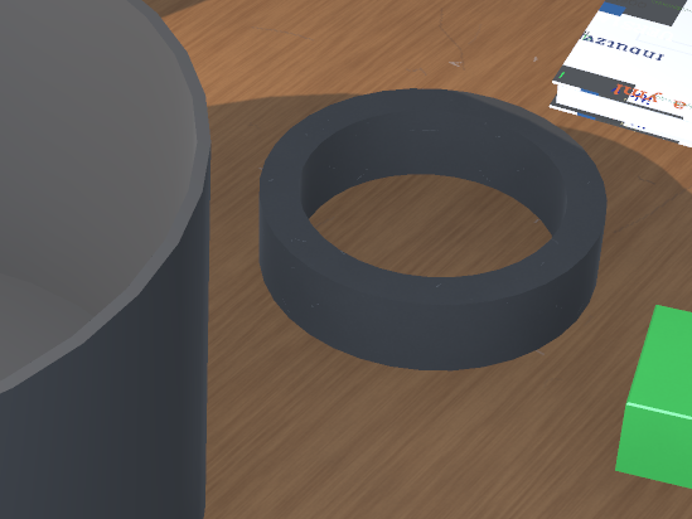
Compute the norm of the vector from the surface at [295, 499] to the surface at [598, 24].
0.23 m.
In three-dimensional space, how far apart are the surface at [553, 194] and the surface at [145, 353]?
0.21 m.
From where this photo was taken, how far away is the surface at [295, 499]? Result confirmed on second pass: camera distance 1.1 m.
1.1 m.
